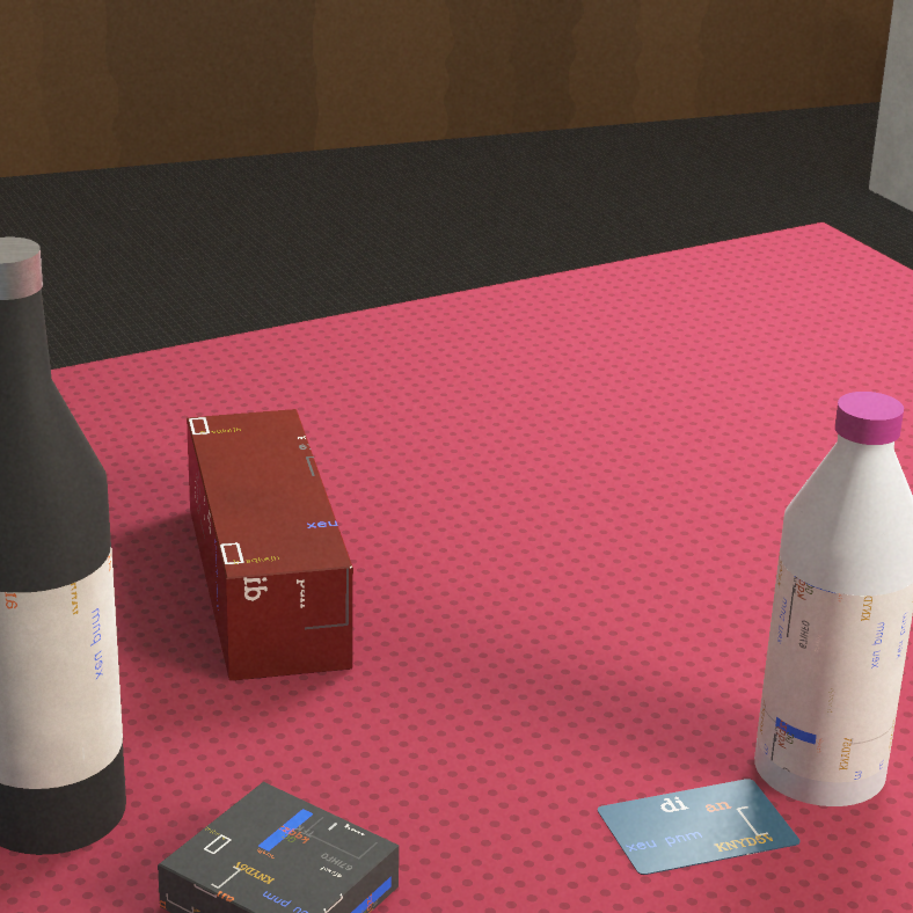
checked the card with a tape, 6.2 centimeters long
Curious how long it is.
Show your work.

Real size ≈ 6.2 cm (given)
So the length is 6.2 cm.
